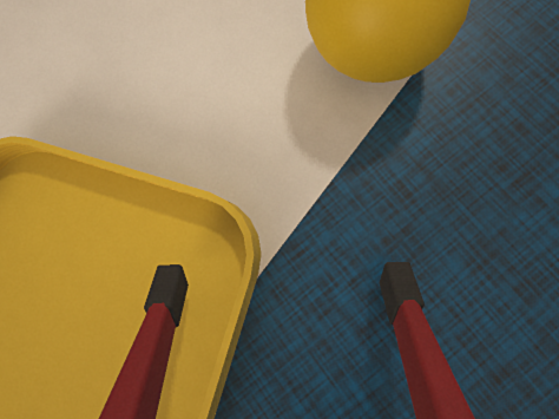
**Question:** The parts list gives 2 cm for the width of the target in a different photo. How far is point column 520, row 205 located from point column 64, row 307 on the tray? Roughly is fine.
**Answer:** 19 cm

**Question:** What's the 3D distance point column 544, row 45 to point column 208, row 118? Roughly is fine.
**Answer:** 15 cm

